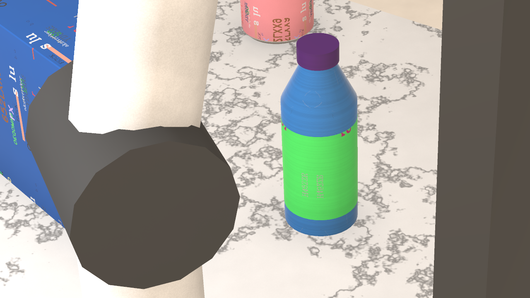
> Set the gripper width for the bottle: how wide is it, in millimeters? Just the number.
54
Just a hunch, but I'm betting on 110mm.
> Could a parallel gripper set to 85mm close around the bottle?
Yes.
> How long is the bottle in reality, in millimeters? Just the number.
155
